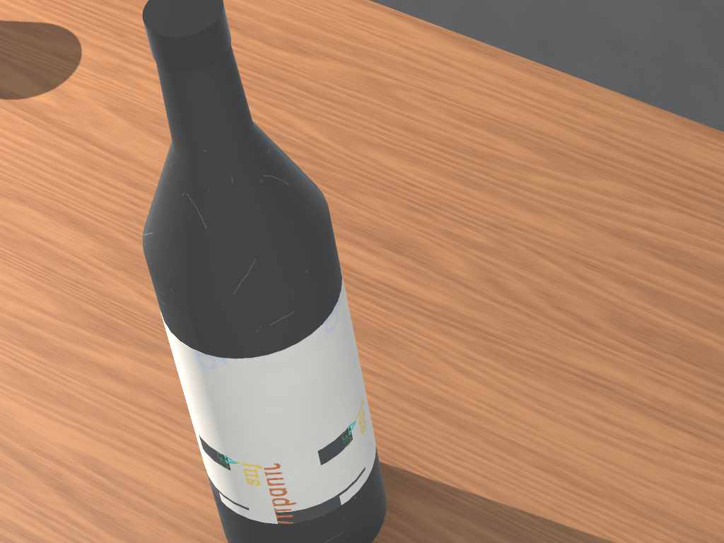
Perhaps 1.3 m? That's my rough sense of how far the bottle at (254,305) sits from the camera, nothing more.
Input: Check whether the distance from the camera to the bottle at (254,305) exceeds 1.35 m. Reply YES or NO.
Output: NO
